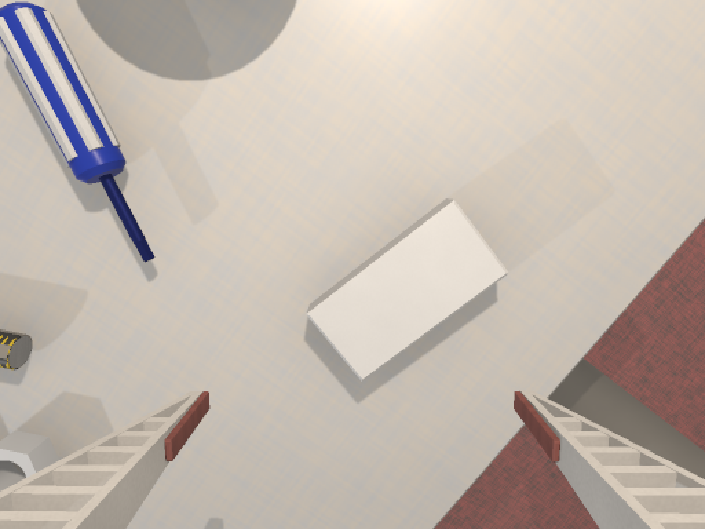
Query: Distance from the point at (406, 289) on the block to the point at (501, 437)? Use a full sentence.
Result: Taking depth into account, the point at (406, 289) on the block and the point at (501, 437) are 10.6 centimetres apart.
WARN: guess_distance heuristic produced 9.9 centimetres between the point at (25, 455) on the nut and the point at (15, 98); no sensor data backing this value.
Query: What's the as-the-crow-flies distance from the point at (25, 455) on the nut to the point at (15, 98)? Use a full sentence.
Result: The segment joining the point at (25, 455) on the nut and the point at (15, 98) has a length of 18 centimetres.
